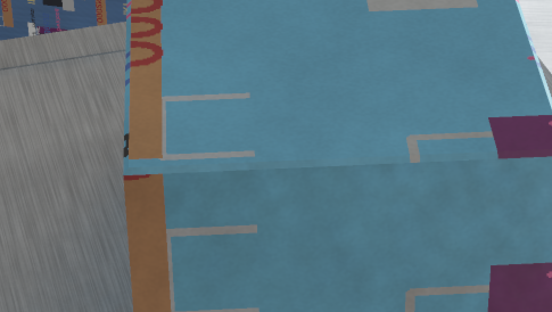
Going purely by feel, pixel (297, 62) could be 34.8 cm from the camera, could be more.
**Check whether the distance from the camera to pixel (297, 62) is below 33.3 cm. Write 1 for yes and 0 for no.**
1

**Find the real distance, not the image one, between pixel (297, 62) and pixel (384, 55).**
About 1.4 cm.

